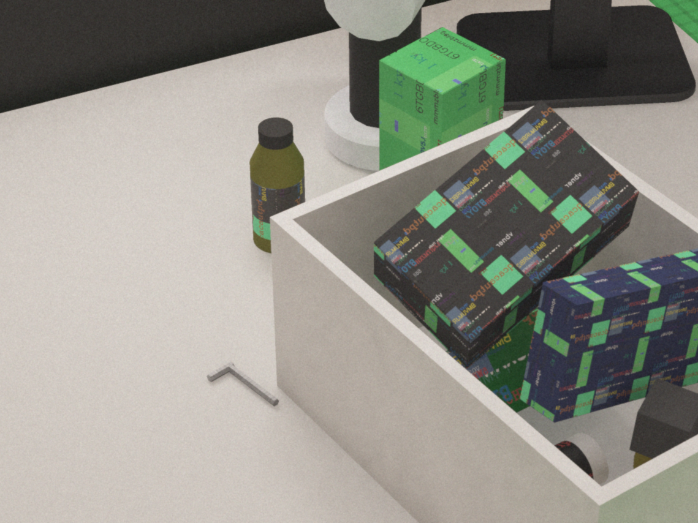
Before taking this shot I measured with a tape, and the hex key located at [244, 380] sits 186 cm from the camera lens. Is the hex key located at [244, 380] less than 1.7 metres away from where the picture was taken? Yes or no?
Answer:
no
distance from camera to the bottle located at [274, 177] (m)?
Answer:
1.96 metres
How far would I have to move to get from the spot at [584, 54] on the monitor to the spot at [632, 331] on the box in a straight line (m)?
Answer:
0.69 metres
